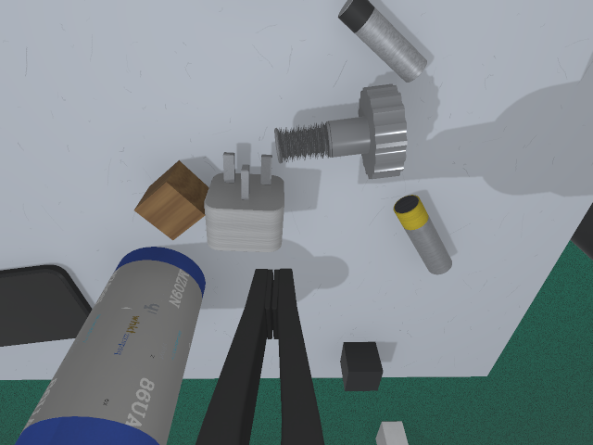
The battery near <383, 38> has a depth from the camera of 17cm.
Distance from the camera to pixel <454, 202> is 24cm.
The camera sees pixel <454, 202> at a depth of 24cm.
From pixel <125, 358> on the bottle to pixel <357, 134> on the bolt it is 16cm.
